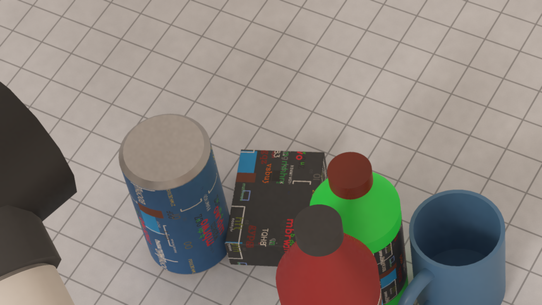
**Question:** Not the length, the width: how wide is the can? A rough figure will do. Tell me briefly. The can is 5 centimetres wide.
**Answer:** 5 centimetres wide.

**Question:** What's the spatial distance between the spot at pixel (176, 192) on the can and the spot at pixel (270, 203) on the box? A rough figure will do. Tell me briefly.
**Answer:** 8 centimetres

